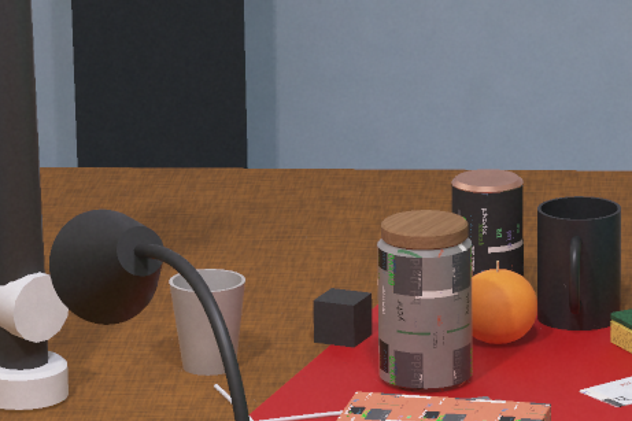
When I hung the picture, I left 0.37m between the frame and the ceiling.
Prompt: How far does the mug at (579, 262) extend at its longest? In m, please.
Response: 0.13

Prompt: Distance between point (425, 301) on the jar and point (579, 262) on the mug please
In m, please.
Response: 0.2

